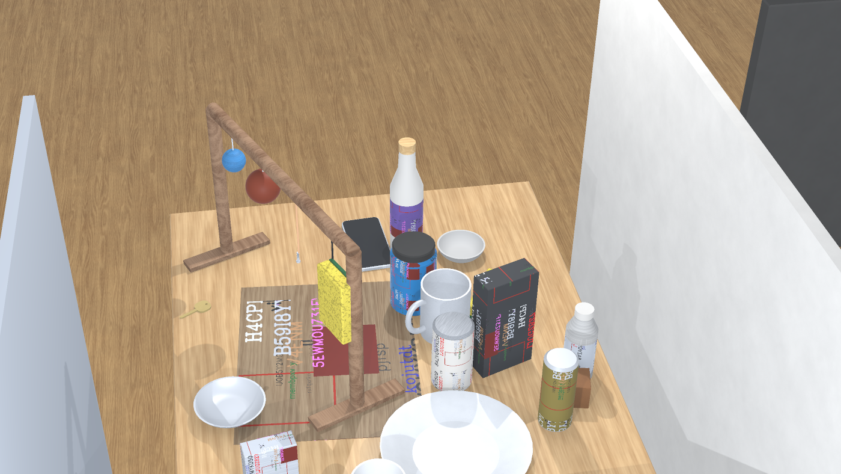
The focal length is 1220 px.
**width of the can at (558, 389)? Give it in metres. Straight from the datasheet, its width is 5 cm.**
0.05 m.

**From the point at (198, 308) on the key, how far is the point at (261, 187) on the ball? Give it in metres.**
0.29 m.

